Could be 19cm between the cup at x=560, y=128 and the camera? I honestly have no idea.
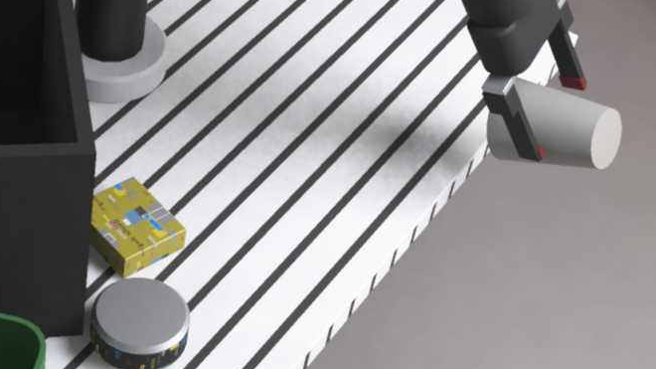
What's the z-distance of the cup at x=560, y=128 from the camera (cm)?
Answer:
Depth: 144.7 centimeters.
